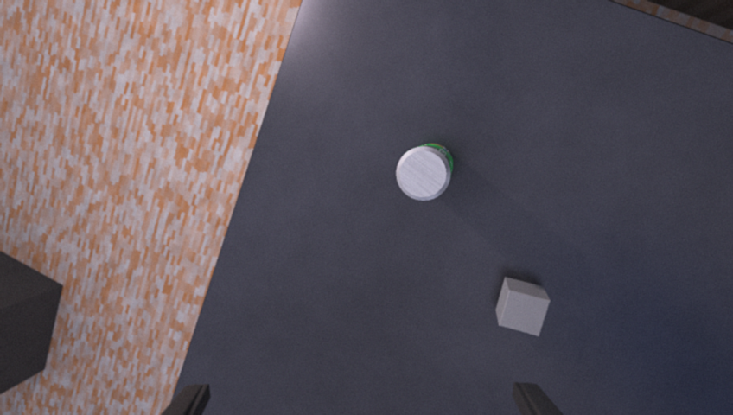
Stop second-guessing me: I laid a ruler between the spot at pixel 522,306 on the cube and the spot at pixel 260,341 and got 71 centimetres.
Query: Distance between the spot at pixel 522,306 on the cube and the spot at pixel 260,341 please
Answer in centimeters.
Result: 71 centimetres
